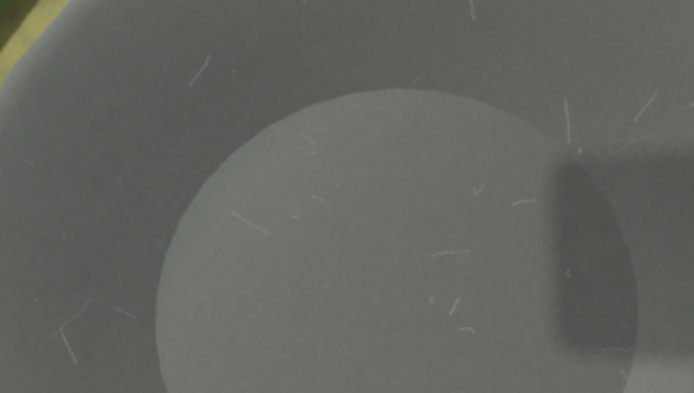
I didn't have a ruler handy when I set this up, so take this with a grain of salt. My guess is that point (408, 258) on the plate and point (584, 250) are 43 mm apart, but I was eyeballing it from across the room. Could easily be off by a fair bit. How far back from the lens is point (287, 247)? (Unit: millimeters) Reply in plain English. I'd estimate 175 mm.
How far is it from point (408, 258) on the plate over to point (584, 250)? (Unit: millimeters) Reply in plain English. About 32 mm apart.
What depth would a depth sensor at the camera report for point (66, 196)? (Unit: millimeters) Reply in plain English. About 162 mm.
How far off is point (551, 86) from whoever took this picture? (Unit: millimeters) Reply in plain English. That's 167 mm.
